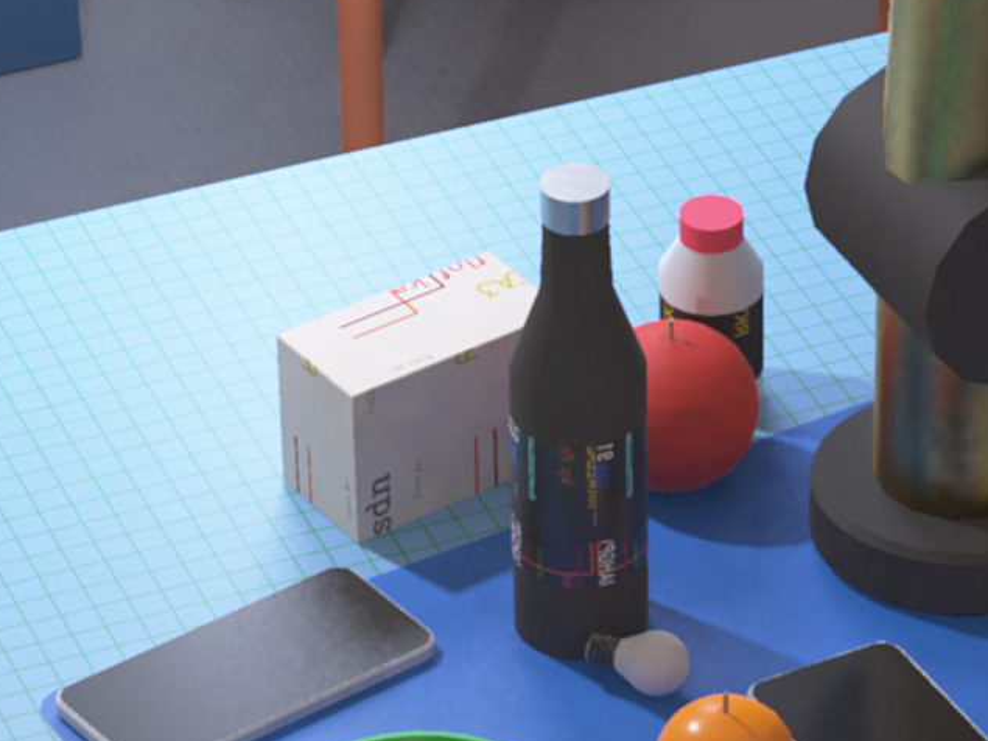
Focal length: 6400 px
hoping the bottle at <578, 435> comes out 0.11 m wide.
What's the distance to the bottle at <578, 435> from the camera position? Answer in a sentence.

That's 2.75 m.

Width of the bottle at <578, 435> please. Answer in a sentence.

That'd be about 0.06 m.

